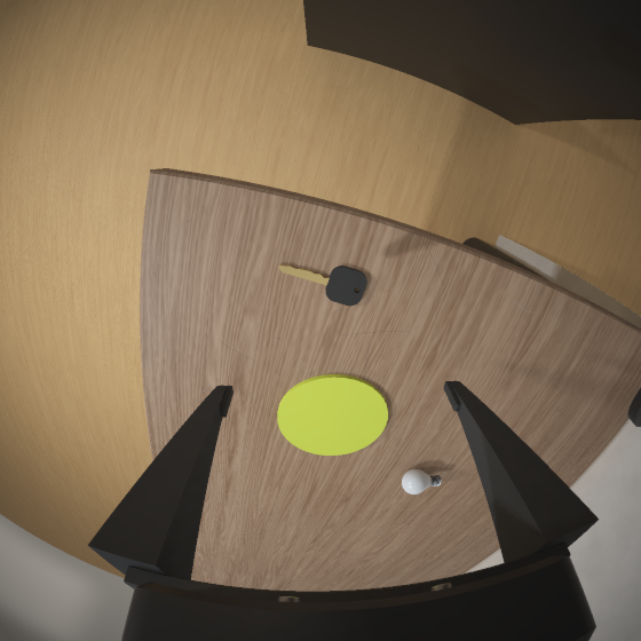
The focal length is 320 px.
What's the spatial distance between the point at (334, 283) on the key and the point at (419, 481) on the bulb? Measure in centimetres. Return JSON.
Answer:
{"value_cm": 21.3}
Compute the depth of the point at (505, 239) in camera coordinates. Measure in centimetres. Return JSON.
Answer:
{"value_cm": 82.1}
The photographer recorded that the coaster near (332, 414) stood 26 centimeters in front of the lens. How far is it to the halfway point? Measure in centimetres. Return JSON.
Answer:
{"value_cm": 13}
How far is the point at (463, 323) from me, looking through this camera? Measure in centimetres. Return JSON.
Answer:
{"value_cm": 22.6}
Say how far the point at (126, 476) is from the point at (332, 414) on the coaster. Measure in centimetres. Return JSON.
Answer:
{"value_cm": 180.8}
